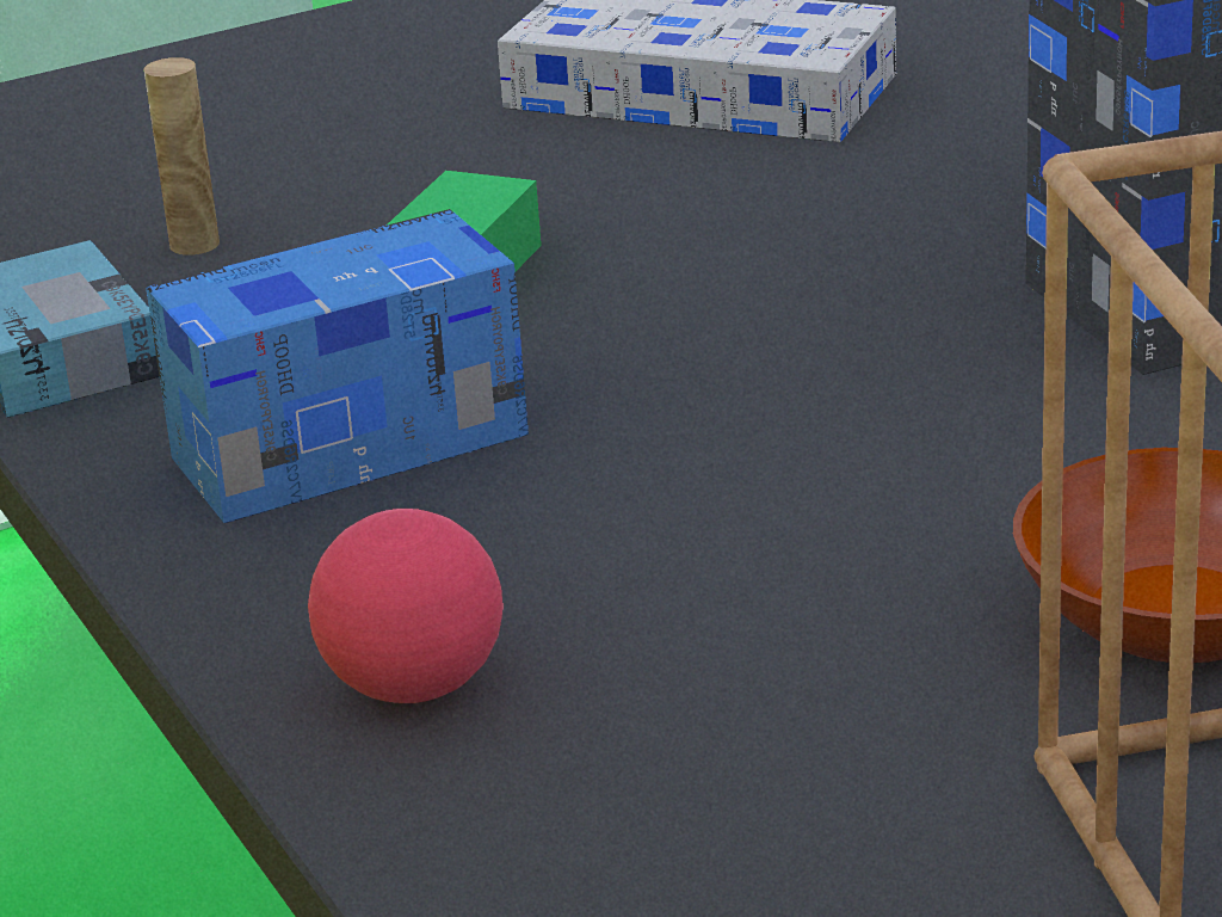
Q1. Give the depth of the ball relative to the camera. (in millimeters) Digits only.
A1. 959

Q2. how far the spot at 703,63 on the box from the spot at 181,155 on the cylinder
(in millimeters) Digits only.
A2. 266

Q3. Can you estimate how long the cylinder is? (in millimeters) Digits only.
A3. 91

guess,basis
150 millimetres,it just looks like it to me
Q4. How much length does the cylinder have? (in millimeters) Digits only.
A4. 91

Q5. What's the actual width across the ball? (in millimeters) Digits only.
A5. 65

